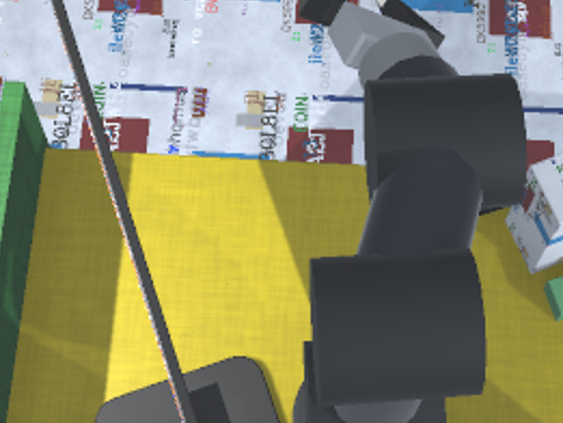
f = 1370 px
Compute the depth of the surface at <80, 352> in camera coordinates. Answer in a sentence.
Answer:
It's about 140 centimetres away.
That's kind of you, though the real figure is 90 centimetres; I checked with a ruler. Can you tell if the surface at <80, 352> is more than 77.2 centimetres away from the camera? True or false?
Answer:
true
